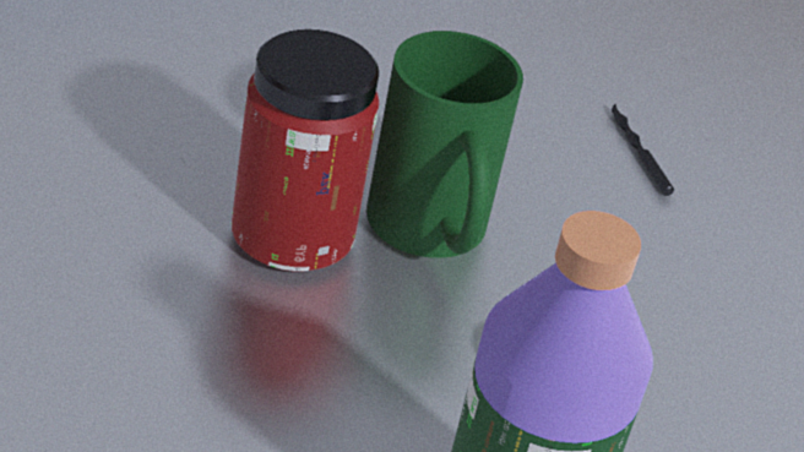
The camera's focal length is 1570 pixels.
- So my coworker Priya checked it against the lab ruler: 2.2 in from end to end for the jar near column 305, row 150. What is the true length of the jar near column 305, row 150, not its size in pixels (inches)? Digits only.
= 2.2
